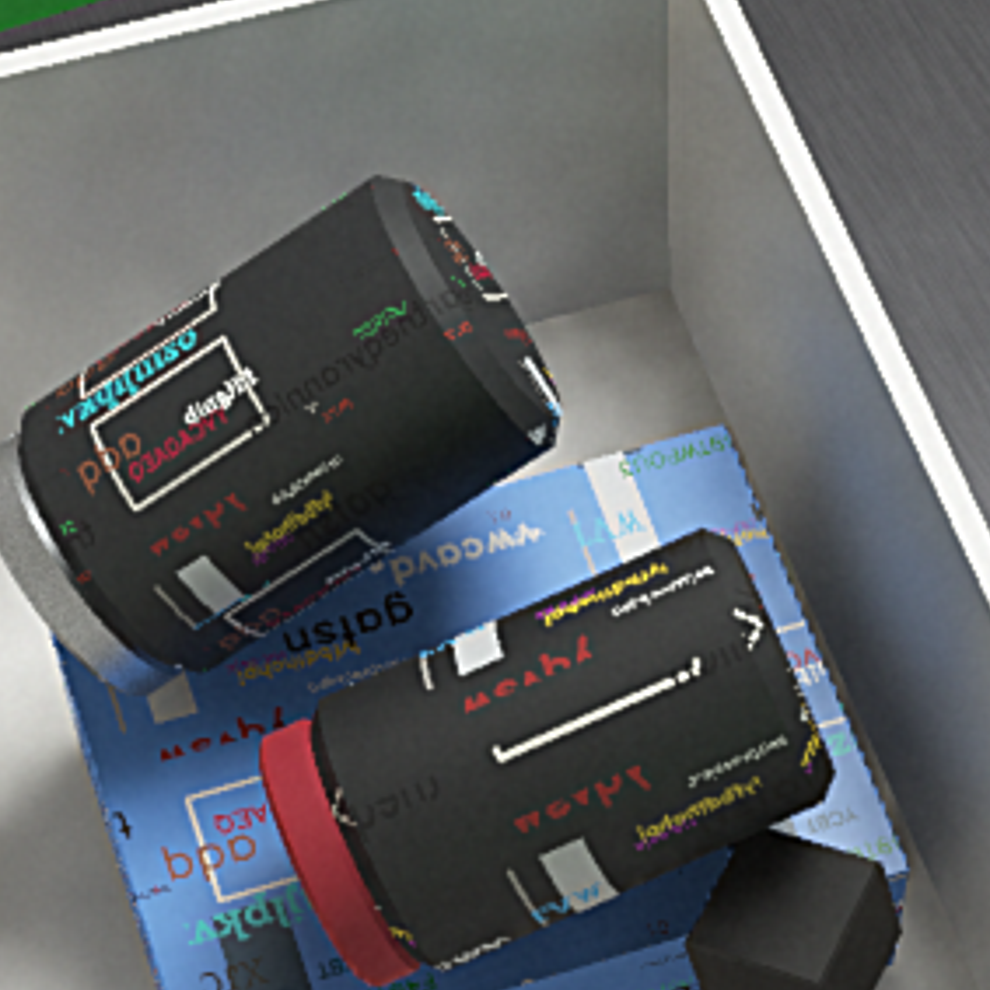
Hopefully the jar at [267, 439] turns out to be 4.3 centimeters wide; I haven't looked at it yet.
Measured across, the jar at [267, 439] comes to 8.4 centimeters.
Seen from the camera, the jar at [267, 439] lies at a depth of 96.2 centimeters.
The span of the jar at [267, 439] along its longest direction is 15.4 centimeters.
